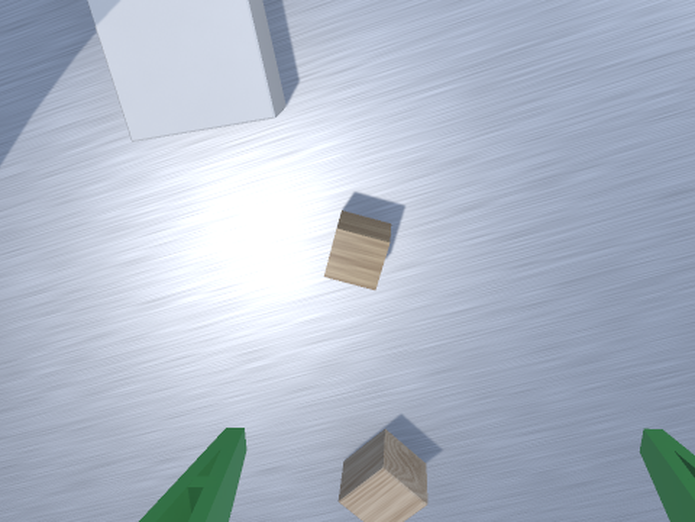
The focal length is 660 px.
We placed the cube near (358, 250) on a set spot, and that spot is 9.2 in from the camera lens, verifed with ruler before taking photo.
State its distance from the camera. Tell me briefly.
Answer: 9.2 in, going by the figure you gave.
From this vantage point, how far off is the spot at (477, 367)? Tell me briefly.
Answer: It's 10.7 in away.
